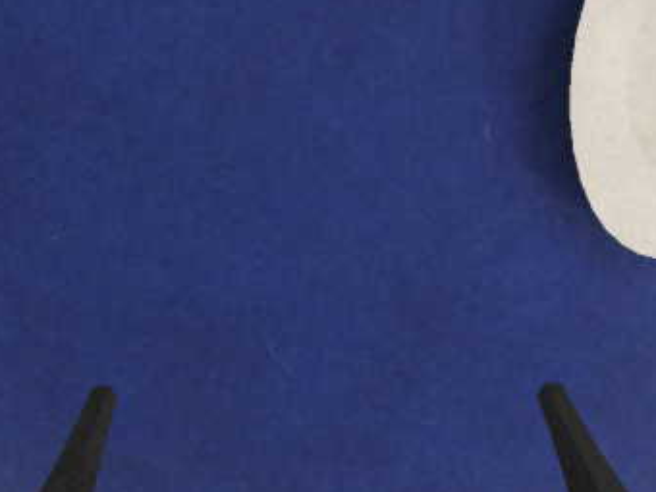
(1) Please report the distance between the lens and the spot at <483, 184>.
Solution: 14.6 cm
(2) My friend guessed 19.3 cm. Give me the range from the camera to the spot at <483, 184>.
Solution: 14.6 cm
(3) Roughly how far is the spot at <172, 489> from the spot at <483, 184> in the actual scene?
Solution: 28.2 cm
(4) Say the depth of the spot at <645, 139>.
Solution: 13.1 cm
